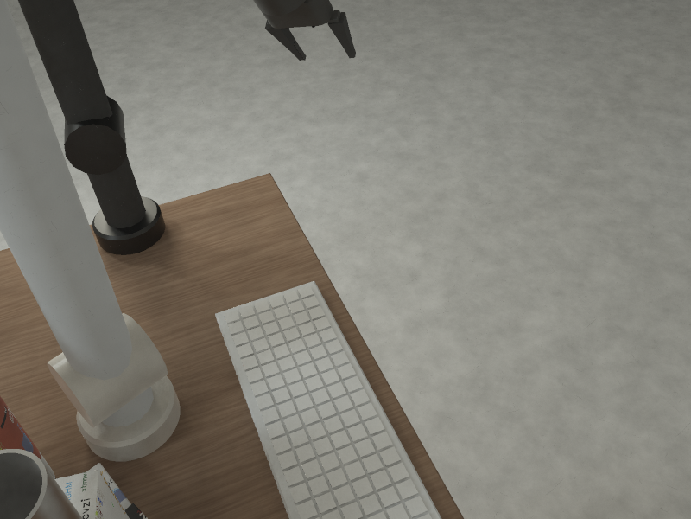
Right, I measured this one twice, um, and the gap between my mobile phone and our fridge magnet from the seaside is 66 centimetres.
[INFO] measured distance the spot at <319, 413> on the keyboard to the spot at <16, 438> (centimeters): 28.9
